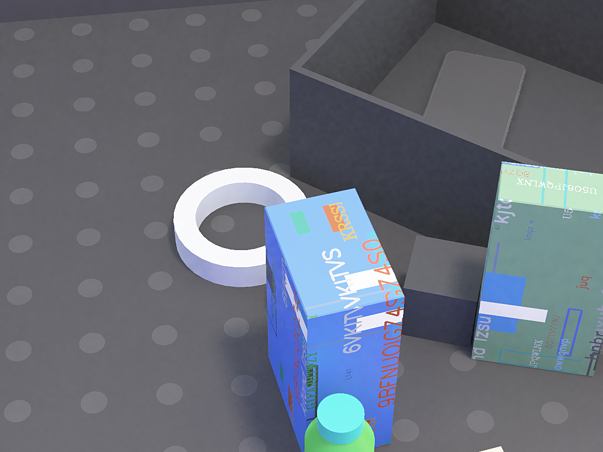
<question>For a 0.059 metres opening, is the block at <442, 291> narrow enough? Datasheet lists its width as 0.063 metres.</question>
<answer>nope</answer>
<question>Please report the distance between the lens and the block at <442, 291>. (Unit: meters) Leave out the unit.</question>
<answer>1.045</answer>
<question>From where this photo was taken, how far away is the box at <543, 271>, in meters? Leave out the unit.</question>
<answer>0.979</answer>
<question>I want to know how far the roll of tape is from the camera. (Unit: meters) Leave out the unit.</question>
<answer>1.185</answer>
